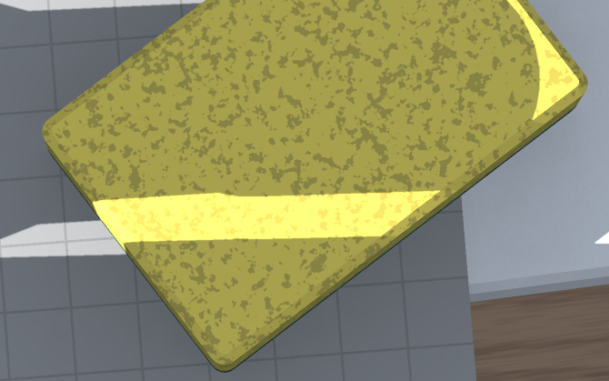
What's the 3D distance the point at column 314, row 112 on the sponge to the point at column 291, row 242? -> 2.7 cm
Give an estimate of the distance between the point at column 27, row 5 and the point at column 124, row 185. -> 5.6 cm
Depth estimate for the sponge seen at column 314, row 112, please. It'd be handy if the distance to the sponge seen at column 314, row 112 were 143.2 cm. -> 97.5 cm
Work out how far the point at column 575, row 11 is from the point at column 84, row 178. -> 11.5 cm
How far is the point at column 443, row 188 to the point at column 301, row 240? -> 3.1 cm
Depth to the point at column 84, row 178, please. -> 97.3 cm
